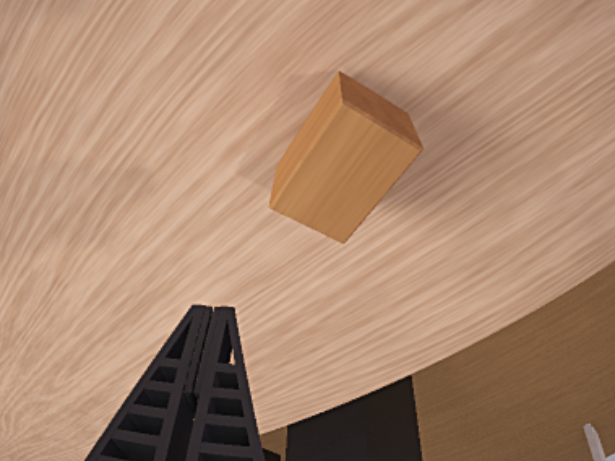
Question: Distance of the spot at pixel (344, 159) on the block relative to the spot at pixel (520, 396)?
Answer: 235.1 centimetres.

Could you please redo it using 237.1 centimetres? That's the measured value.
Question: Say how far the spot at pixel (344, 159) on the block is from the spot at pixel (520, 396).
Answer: 237.1 centimetres.

